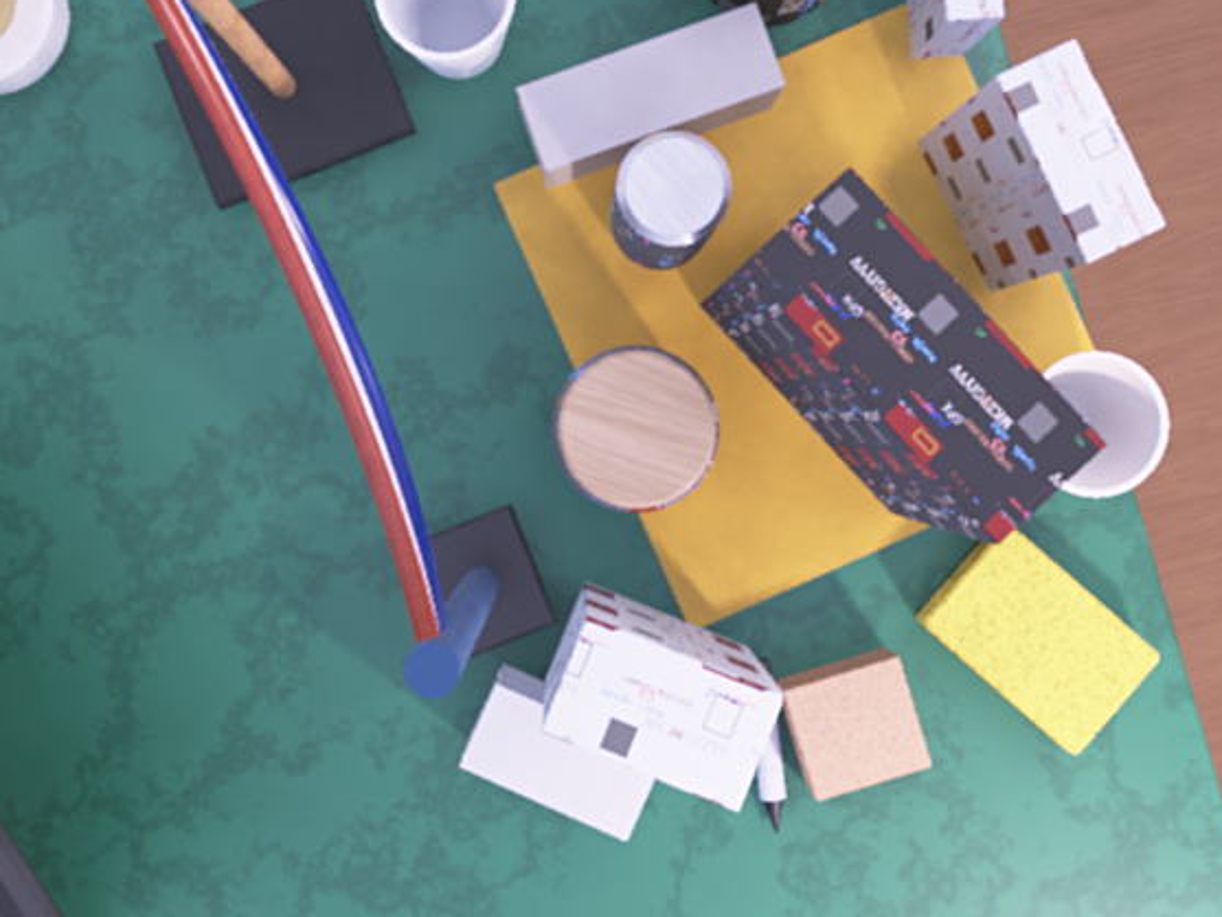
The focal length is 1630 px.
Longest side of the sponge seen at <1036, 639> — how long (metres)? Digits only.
0.109
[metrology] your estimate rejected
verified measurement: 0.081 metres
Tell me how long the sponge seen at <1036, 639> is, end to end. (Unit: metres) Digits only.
0.081
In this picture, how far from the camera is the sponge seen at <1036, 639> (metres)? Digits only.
0.631
